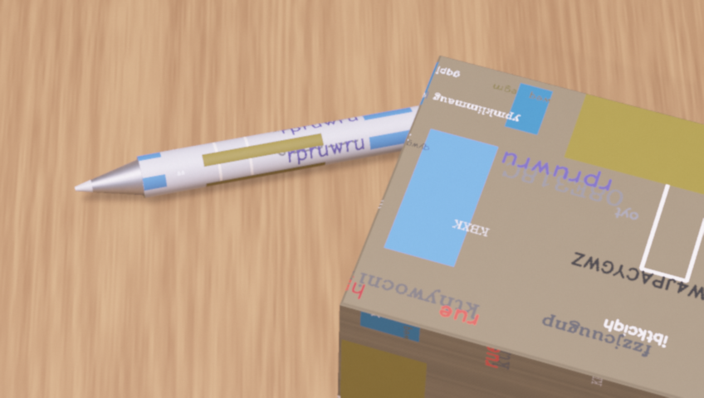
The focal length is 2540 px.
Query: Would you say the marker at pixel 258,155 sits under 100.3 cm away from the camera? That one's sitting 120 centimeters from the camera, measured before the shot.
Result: no
